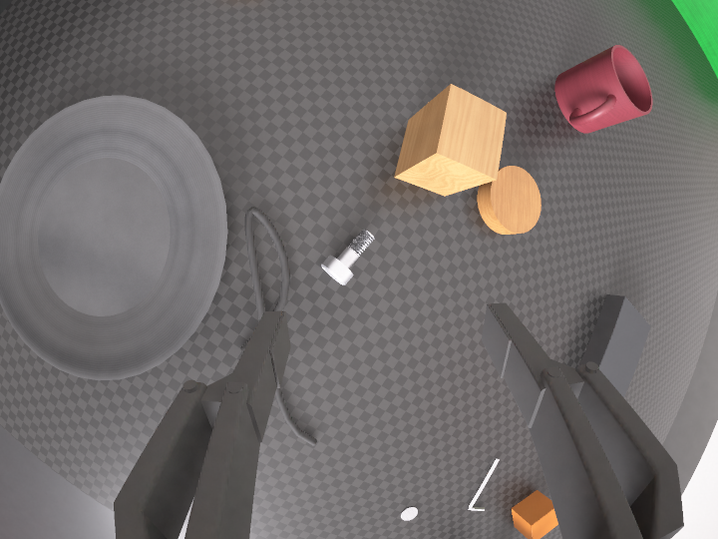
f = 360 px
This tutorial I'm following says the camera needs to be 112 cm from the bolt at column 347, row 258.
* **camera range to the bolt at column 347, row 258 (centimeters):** 25.7
